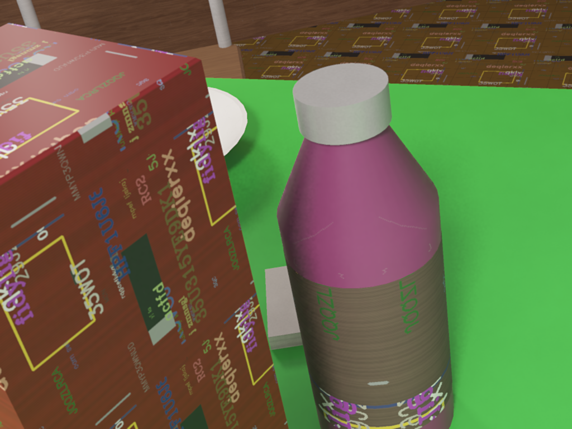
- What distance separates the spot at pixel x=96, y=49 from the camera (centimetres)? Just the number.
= 19.2
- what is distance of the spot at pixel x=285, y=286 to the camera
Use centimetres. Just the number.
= 40.6
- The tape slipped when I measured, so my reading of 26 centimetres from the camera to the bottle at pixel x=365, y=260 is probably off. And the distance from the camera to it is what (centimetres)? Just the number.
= 26.4
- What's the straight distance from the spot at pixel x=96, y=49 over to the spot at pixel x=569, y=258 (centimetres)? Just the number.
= 28.1
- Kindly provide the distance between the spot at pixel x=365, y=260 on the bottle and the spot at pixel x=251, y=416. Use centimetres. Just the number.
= 6.5
